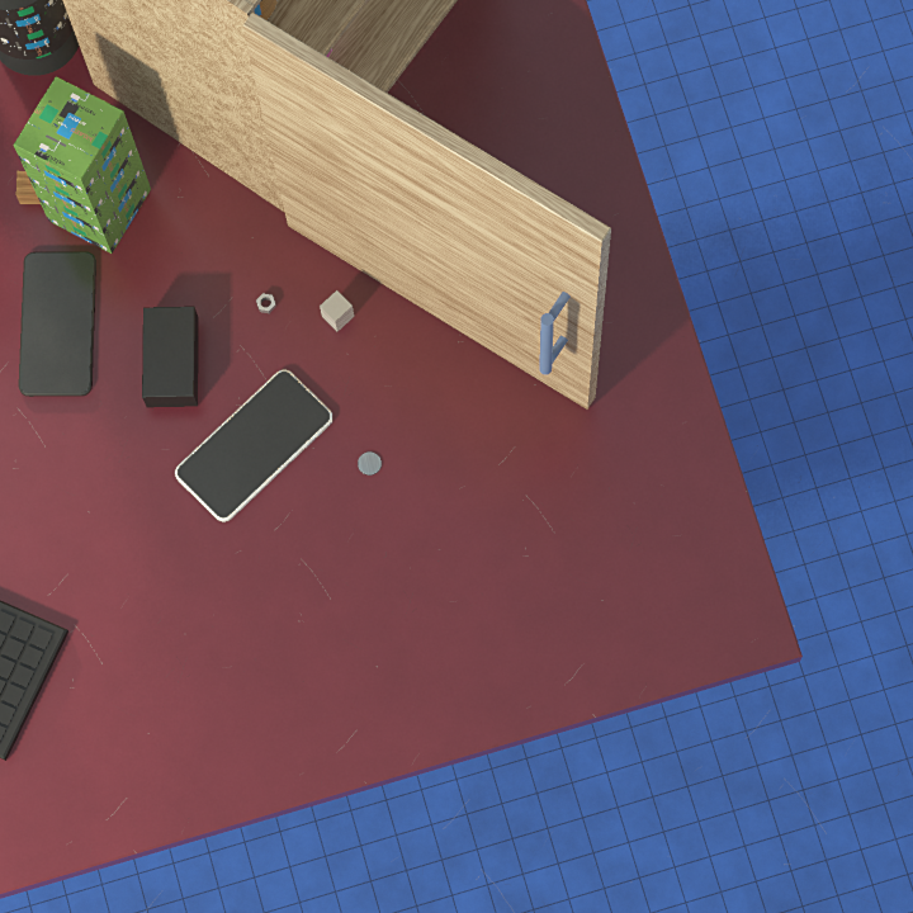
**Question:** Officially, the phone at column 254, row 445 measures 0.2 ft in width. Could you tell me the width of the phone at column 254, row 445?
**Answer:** 0.2 ft

